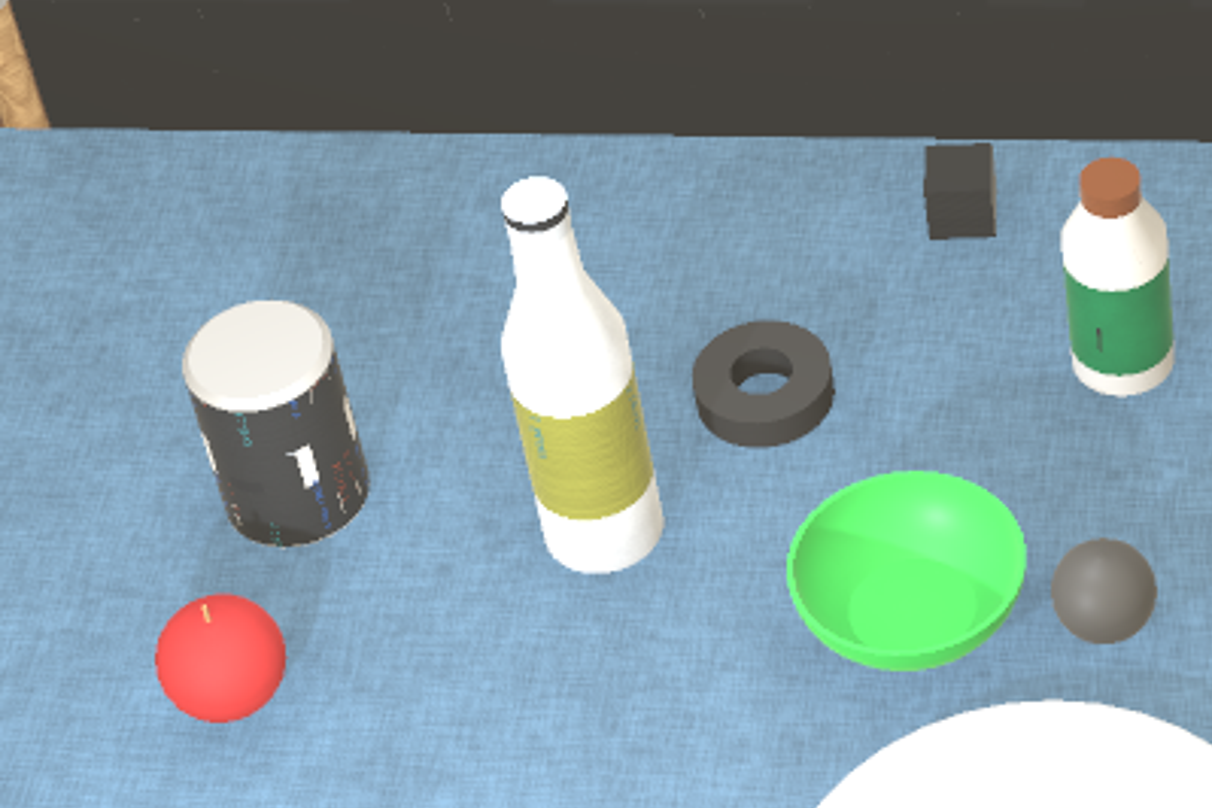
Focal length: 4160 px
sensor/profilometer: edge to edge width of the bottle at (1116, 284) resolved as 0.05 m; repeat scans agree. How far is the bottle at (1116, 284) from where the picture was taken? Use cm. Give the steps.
Actual size ≈ 5.0 cm (from the question)
Edges: (1067, 280), (1167, 272)
Size in pixels = √((1167 - 1067)² + (280 - 272)²) = 100 px
Depth = focal length × actual size / size in pixels = 4160 × 5.0 / 100 = 208.0 cm
